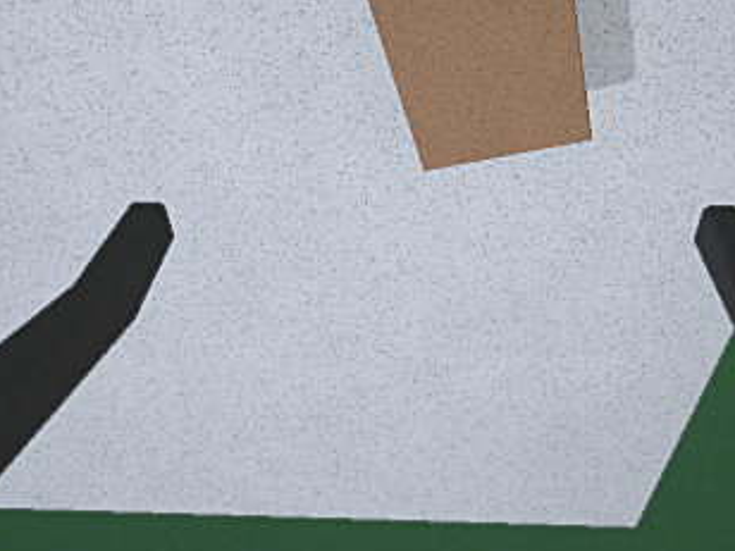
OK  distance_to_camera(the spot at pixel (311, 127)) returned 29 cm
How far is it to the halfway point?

14.5 cm

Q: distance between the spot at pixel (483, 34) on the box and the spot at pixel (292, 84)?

9.1 cm

